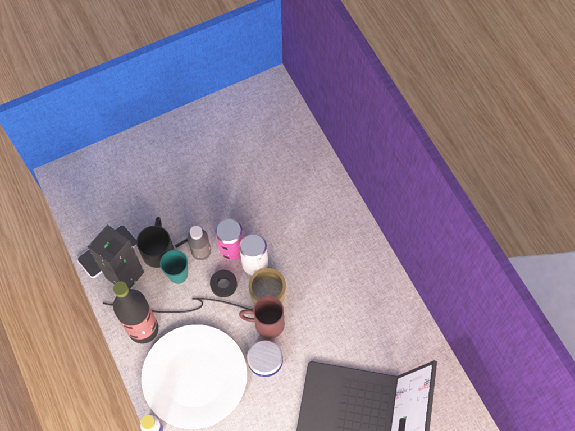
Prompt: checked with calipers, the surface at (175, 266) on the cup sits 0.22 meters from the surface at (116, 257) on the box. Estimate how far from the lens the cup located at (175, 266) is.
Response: 2.09 meters

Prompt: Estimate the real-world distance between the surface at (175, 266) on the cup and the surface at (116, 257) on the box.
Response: 0.22 meters

